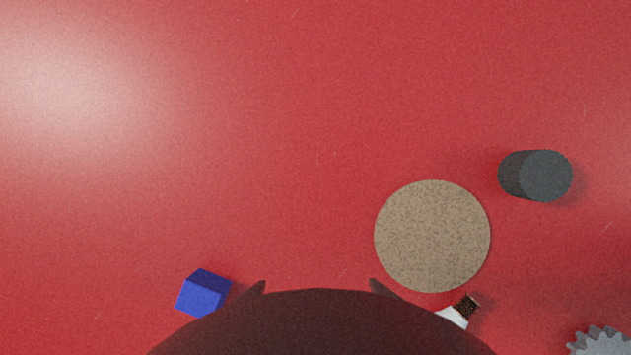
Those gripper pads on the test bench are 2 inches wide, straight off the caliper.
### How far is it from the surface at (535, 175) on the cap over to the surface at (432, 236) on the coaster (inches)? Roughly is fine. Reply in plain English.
About 3 inches, straight-line.

